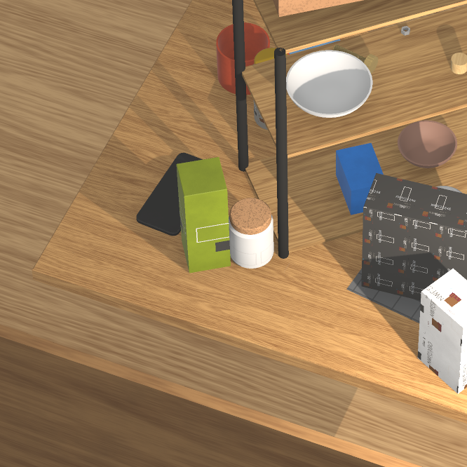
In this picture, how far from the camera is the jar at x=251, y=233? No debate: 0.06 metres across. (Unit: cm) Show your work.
True size ≈ 6.0 cm (from the question)
Edges: (229, 233), (273, 233)
Size in the image = 273 - 229 = 44 px
Focal length ≈ 2500 px
Distance from the camera = focal length × true size / size in the image = 2500 × 6.0 / 44 = 340.9 cm
